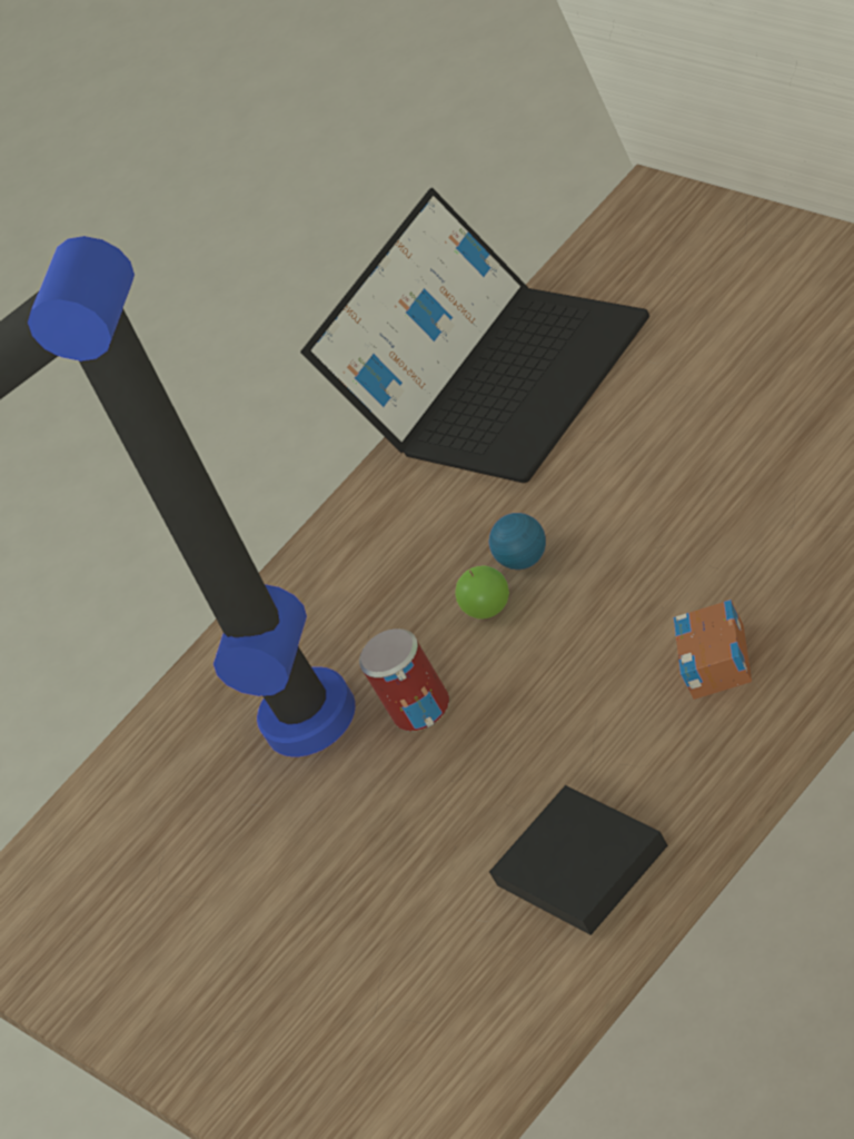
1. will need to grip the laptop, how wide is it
Approx. 0.34 meters
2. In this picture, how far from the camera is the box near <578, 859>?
Approx. 3.63 meters
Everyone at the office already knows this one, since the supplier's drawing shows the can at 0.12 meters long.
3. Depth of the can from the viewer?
Approx. 3.72 meters
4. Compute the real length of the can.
0.12 meters
